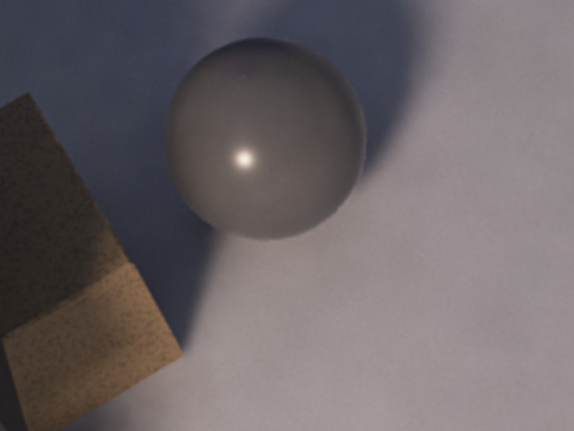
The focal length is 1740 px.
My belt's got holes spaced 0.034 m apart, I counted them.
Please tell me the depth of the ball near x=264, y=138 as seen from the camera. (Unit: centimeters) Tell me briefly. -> Depth: 45.6 cm.
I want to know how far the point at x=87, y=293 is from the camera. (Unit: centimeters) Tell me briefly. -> 44.2 cm, roughly.
